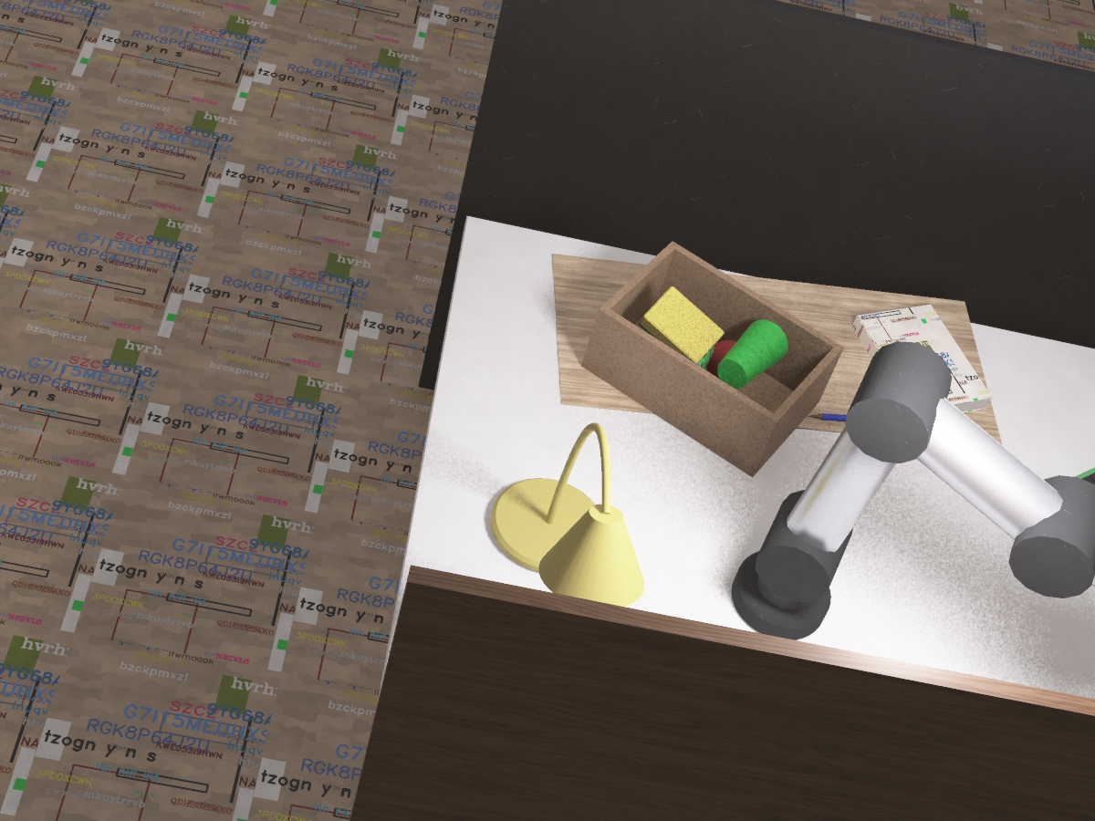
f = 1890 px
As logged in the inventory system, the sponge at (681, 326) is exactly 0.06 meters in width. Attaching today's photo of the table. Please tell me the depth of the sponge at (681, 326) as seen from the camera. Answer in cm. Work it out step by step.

Physical span ≈ 6.0 cm, as given
Edge pixels: (666, 344), (698, 308)
Apparent span = √((698 - 666)² + (344 - 308)²) = 48 px
Distance from the camera = focal length · physical span / apparent span = 1890 · 6.0 / 48 = 236.2 cm
